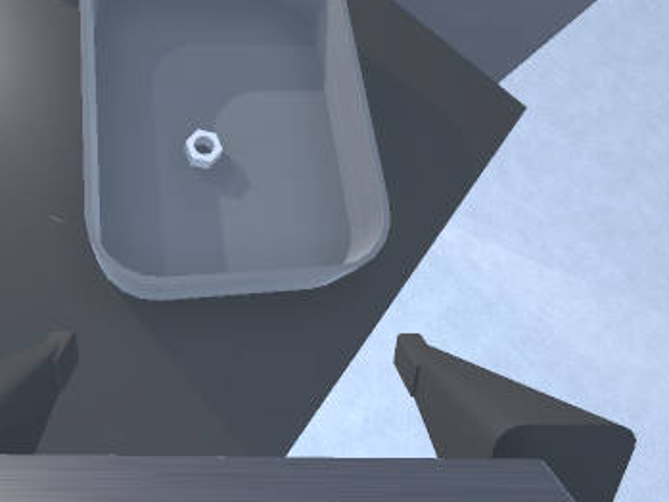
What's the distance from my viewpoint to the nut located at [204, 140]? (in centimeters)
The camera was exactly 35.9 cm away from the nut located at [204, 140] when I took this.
35.9
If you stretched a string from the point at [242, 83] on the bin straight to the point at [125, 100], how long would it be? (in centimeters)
10.2
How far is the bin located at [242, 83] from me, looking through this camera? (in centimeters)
39.4
